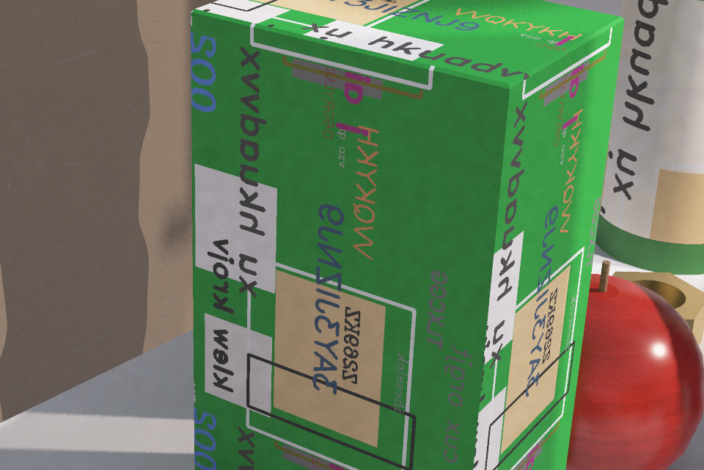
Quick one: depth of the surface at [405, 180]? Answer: 33.1 cm
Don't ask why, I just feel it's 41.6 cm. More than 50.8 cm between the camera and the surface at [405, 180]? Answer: nope
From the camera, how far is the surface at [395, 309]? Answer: 34.7 cm
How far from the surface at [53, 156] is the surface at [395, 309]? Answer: 54.6 cm
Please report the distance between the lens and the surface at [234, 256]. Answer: 37 cm
